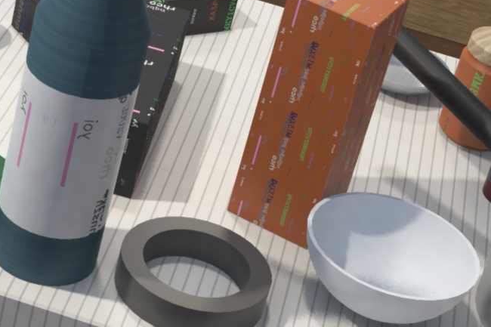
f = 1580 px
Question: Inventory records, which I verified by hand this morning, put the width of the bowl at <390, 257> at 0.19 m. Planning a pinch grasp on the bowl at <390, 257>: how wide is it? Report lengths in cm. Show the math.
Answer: Actual span = 19.0 cm (given)
Answer: 19.0 cm
